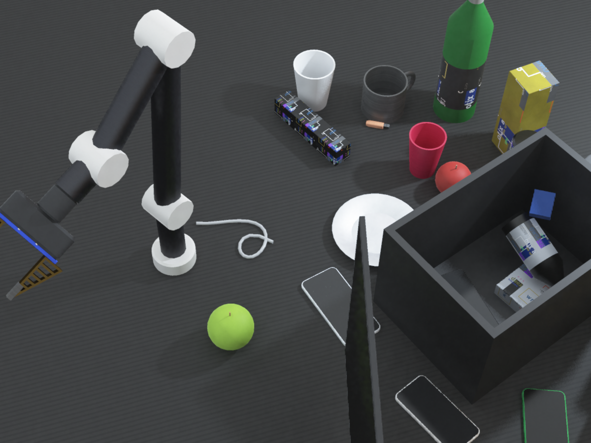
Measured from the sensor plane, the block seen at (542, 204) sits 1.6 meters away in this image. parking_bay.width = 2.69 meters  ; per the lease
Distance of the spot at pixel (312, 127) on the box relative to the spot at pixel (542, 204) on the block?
0.44 meters
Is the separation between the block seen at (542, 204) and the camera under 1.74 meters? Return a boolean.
True
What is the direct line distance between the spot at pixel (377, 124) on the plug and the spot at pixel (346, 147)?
0.1 meters
